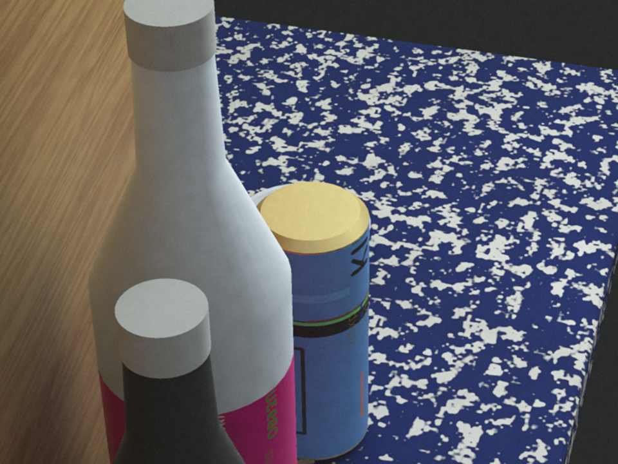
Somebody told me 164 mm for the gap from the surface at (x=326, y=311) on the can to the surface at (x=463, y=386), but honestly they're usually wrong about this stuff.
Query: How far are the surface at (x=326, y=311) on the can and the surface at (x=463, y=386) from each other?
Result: about 131 mm
